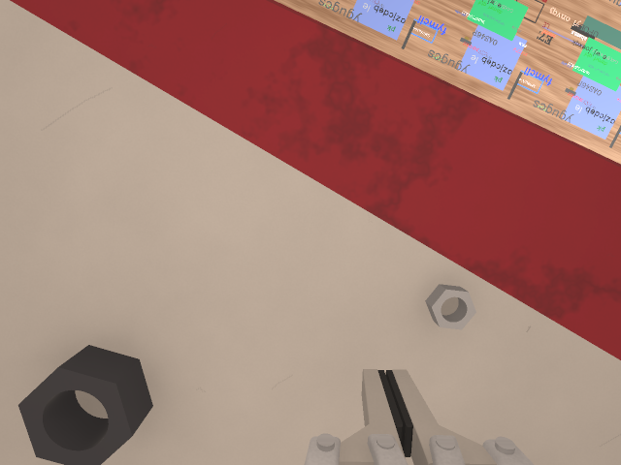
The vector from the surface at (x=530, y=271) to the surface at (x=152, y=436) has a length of 17.9 cm.
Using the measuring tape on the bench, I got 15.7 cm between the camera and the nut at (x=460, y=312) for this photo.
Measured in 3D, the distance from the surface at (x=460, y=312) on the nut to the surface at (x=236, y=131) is 11.8 cm.
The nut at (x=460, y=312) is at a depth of 15.7 cm.
